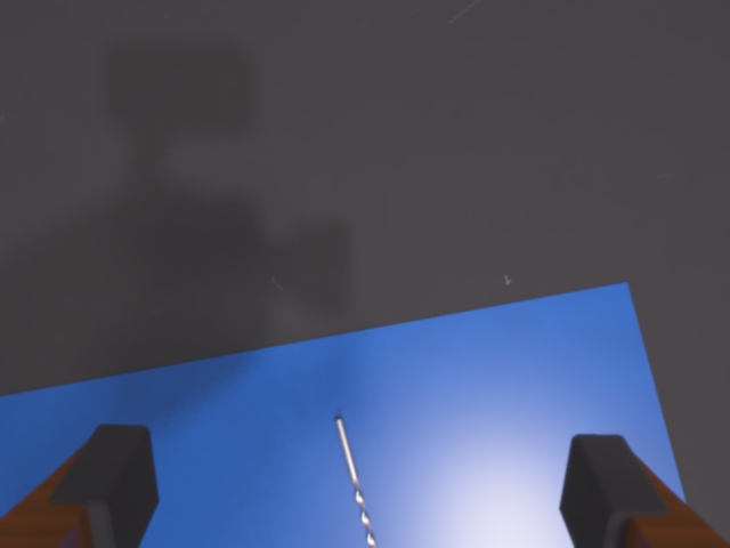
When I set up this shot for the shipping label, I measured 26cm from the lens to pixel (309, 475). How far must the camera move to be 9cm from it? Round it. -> 17cm.
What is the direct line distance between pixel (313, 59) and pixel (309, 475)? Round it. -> 19cm.
